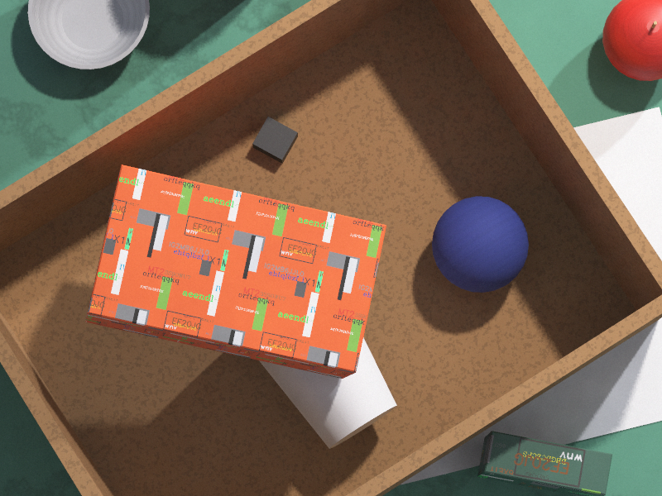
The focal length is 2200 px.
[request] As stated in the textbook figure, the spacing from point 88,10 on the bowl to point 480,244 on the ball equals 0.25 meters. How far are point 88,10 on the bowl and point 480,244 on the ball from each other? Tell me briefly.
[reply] I get 0.25 meters.
